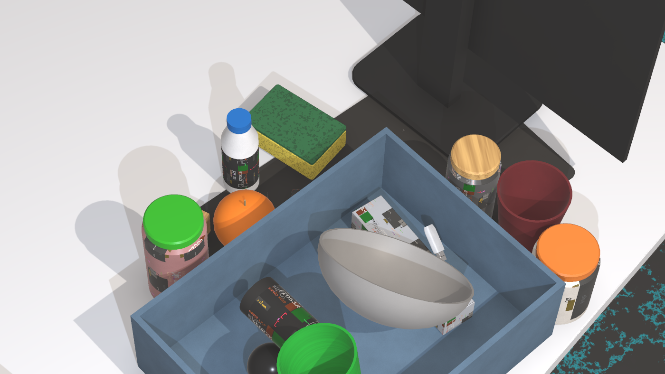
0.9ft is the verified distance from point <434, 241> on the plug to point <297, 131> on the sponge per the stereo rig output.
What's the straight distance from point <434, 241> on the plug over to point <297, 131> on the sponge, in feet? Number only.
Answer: 0.9
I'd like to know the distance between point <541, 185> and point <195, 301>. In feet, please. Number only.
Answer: 1.7
